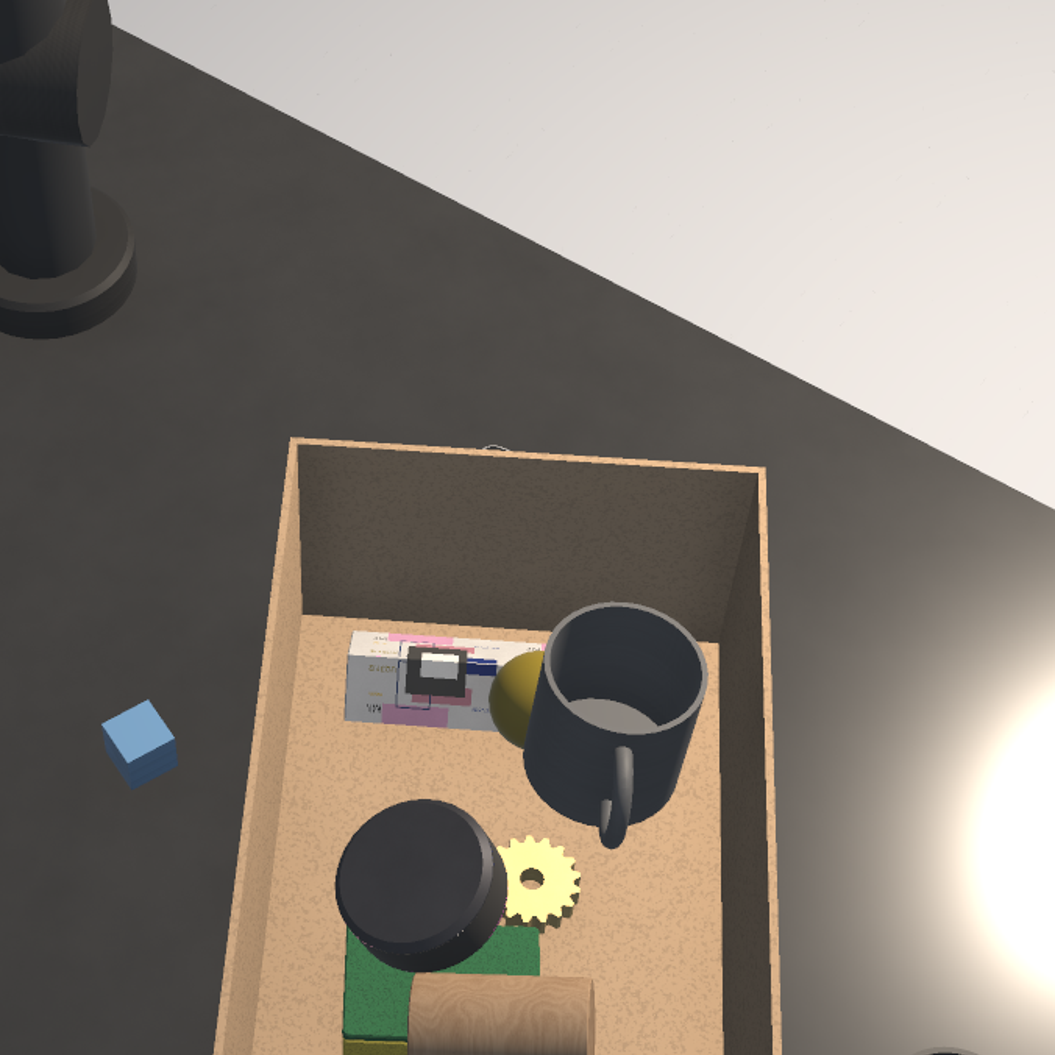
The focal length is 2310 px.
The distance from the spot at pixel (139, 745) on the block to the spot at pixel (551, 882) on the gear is 24.6 centimeters.
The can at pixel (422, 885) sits 116.9 centimeters from the camera.
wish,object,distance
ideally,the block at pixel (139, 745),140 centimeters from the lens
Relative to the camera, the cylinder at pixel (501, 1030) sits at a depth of 114.4 centimeters.
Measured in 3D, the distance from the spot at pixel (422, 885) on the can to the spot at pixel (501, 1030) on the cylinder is 8.2 centimeters.
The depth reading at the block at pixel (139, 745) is 132.4 centimeters.
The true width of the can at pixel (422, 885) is 8.3 centimeters.
